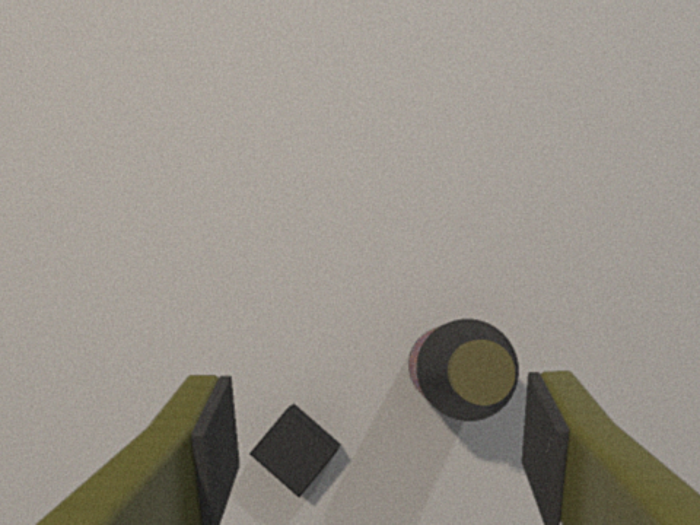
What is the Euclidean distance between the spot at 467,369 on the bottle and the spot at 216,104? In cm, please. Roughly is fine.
29 centimeters

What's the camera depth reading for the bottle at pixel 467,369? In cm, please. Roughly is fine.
28 centimeters

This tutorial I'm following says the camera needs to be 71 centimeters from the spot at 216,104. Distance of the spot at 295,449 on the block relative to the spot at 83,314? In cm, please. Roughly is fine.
18 centimeters

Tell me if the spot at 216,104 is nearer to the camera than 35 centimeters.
No

